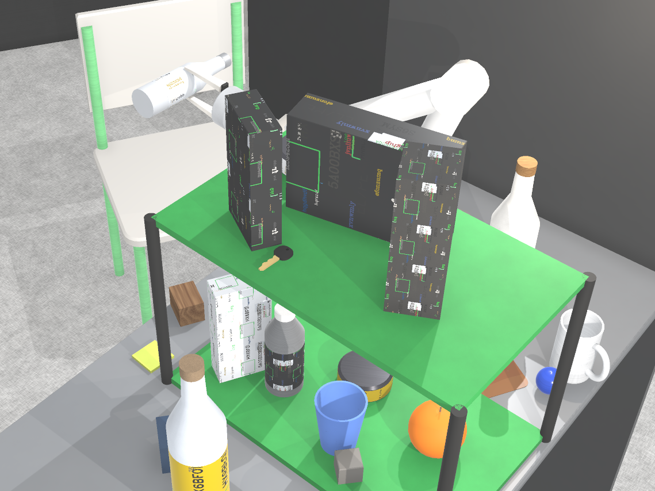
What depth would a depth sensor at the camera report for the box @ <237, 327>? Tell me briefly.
Looks like 153 cm.
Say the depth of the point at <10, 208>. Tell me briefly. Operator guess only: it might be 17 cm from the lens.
Depth: 327 cm.
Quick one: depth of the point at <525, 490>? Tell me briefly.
Estimated at 239 cm.
